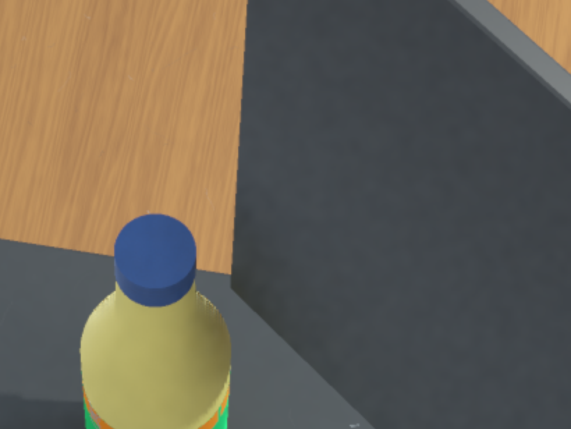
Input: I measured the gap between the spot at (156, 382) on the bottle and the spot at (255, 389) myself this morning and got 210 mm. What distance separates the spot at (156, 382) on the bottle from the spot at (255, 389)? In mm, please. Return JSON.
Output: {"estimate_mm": 210}
